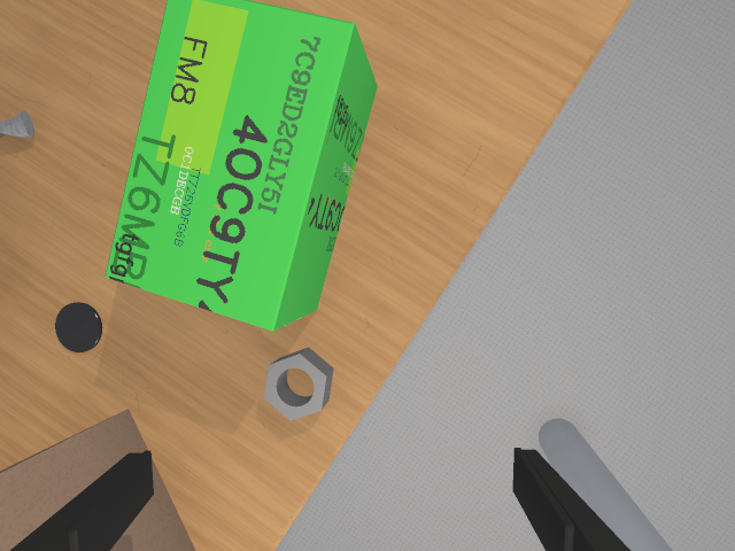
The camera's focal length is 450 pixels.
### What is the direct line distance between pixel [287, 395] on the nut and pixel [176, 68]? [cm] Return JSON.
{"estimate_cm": 13.5}

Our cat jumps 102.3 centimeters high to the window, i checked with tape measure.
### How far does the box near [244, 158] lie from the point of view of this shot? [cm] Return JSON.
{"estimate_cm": 14.6}

